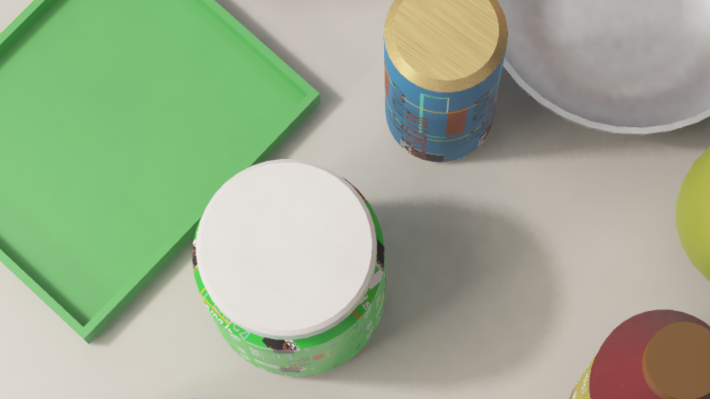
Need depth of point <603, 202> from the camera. The z-distance from the camera to point <603, 202> is 97.9 cm.
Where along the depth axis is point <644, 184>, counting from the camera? The scene depth at point <644, 184> is 98 cm.
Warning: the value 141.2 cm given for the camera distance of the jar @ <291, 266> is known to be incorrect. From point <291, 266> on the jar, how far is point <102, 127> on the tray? A string stretched from point <291, 266> on the jar to point <102, 127> on the tray would measure 17.1 cm.
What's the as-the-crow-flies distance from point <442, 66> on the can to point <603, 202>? The vector from point <442, 66> on the can to point <603, 202> has a length of 15.9 cm.
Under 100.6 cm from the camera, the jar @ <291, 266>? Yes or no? yes
